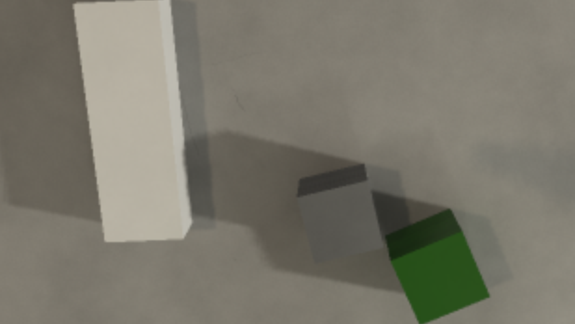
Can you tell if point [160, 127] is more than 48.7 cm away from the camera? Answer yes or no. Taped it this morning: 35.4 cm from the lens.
no
